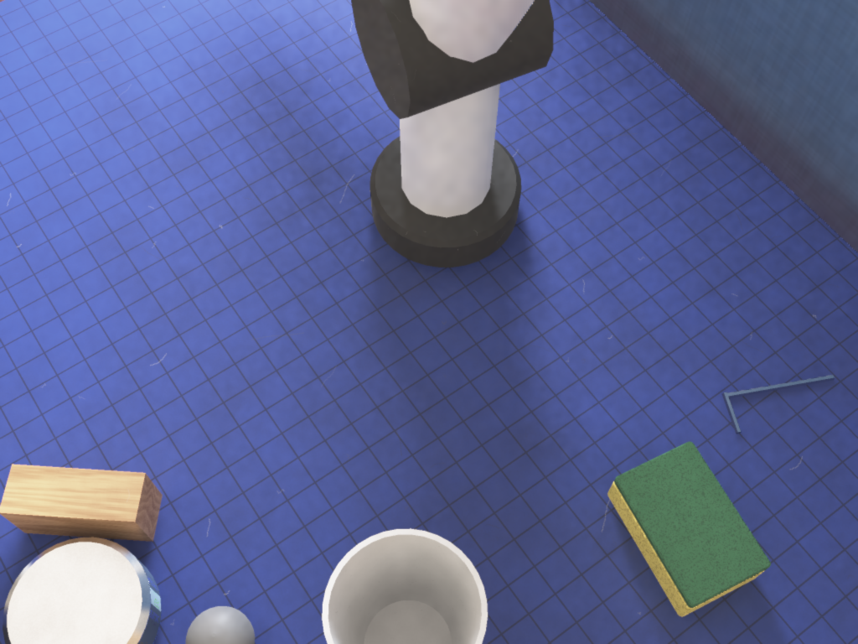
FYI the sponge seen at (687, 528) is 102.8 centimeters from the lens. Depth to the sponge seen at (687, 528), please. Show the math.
Distance from the camera = 102.8 cm (from the question)
No estimate is needed, so the answer is 102.8 cm.
